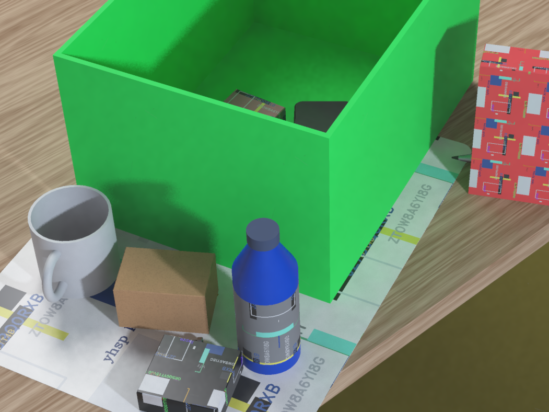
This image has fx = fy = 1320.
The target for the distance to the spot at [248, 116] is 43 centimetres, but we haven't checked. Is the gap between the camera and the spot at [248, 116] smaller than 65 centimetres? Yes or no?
No
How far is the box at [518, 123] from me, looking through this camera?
137 centimetres
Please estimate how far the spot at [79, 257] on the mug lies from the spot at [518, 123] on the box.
47 centimetres
